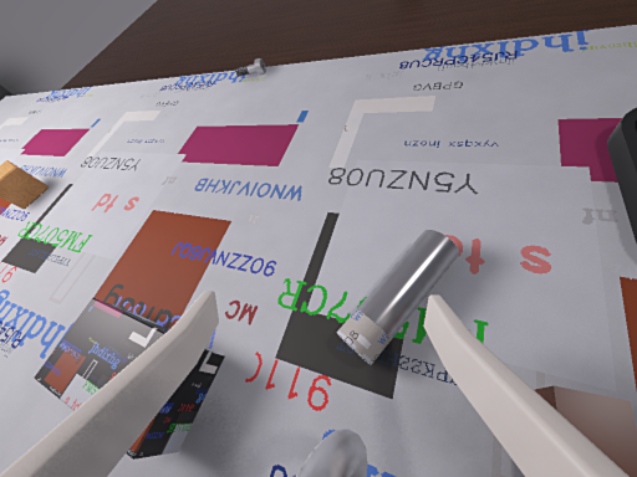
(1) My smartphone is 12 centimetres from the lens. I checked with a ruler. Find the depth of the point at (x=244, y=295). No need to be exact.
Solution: The distance from the camera to the point at (x=244, y=295) is 18 centimetres.
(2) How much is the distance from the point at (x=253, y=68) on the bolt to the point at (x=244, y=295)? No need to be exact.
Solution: Going straight from the point at (x=253, y=68) on the bolt to the point at (x=244, y=295) covers 26 centimetres.
